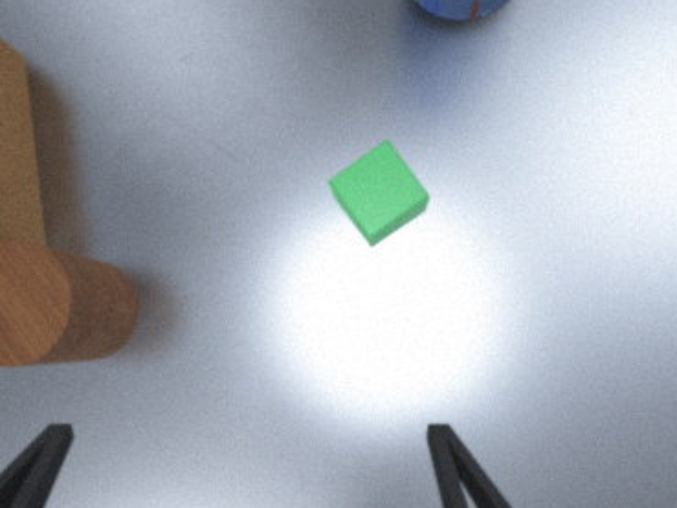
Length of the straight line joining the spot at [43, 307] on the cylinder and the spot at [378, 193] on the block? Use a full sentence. Measured in 3D, the distance from the spot at [43, 307] on the cylinder to the spot at [378, 193] on the block is 130 mm.
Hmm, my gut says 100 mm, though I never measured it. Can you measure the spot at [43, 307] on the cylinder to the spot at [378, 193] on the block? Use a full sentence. A string stretched from the spot at [43, 307] on the cylinder to the spot at [378, 193] on the block would measure 130 mm.
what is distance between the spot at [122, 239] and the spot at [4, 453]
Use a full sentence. As the crow flies, the spot at [122, 239] to the spot at [4, 453] is 111 mm.
